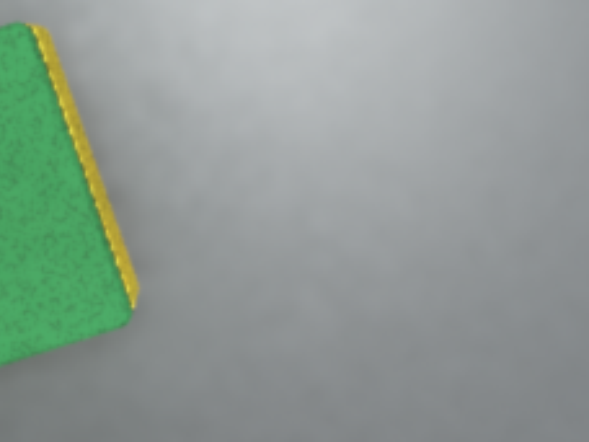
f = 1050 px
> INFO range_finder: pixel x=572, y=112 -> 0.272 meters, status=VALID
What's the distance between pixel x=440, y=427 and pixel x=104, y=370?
0.091 meters
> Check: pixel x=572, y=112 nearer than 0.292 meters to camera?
Yes
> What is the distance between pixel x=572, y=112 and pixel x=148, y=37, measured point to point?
0.107 meters
